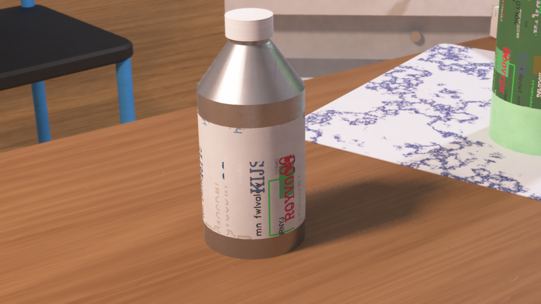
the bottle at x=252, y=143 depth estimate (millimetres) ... 565
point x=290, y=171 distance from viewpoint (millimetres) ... 584
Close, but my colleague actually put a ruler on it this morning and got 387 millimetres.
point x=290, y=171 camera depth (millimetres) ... 387
